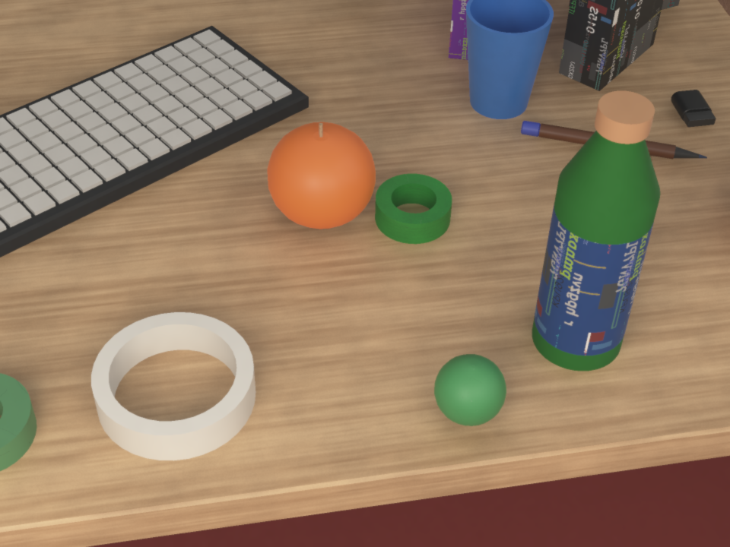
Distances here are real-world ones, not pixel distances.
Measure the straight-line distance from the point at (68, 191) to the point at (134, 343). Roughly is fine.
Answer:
16 cm
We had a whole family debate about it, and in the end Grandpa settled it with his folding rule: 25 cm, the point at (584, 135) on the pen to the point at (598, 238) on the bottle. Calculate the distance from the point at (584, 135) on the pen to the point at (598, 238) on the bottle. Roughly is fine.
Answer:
25 cm
